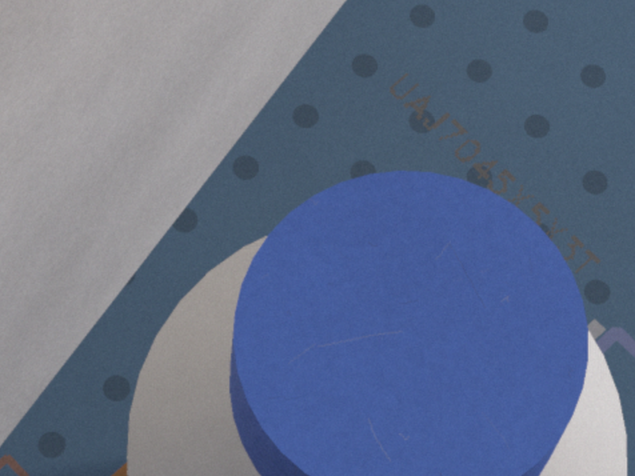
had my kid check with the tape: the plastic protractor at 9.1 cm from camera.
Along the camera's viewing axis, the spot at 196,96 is 30.6 cm out.
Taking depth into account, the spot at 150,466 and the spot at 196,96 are 7.5 cm apart.
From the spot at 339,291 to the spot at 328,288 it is 0.1 cm.
